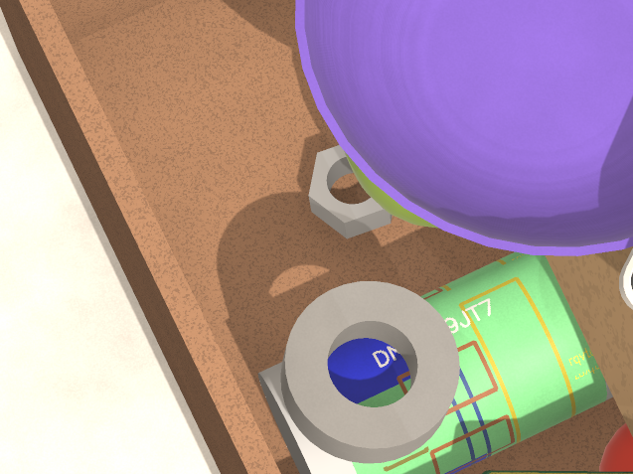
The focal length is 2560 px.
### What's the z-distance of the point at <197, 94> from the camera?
I'd say 41 in.

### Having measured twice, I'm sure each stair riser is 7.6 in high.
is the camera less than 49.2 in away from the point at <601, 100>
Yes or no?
Yes.

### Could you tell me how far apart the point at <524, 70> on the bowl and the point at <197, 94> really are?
Around 8.4 in, point to point.

